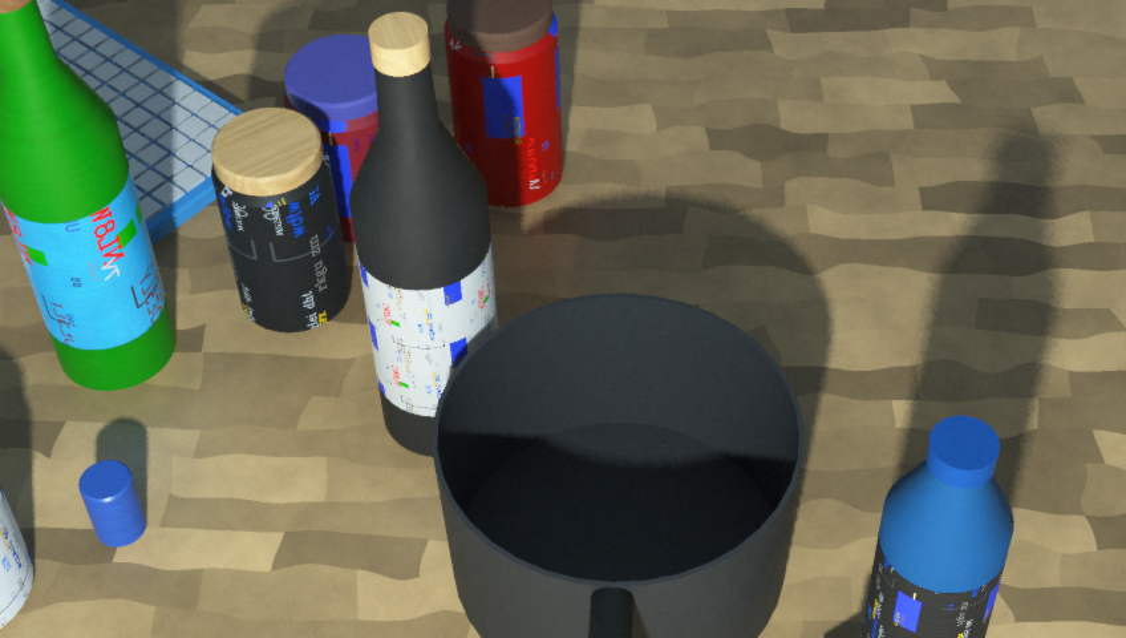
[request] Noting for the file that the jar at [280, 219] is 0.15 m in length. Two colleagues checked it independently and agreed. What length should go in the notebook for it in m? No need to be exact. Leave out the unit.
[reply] 0.15
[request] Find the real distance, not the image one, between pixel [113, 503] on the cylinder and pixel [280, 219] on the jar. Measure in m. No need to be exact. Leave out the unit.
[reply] 0.2
